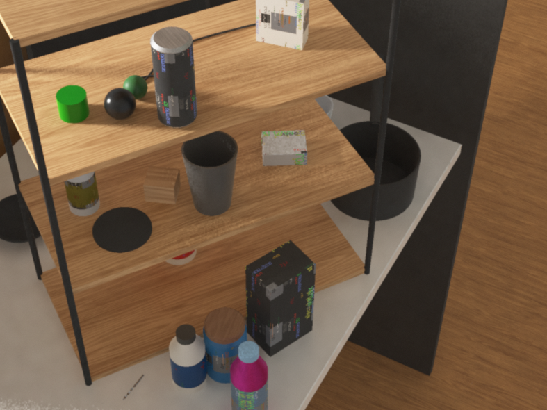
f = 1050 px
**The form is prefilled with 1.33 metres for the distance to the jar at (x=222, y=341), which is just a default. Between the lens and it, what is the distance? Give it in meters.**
1.59

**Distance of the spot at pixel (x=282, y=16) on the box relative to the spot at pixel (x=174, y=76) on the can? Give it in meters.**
0.23

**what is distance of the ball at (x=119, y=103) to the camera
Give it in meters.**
1.39

